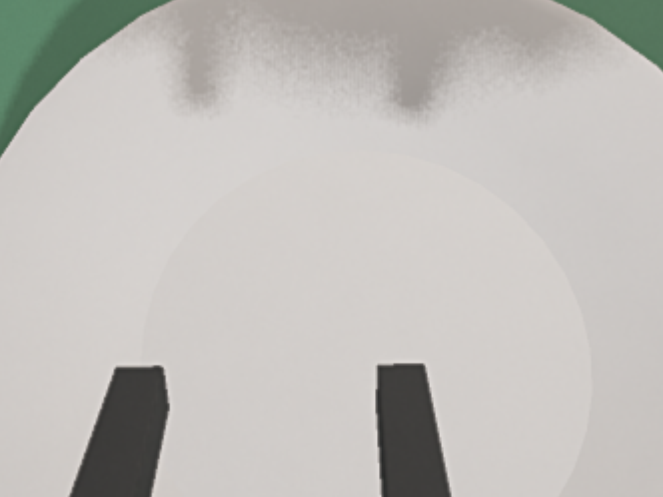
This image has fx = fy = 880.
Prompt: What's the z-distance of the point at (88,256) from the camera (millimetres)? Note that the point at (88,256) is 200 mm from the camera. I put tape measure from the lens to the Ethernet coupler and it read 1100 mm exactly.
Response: 200 mm.

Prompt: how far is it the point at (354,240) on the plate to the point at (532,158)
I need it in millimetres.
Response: Around 43 mm.

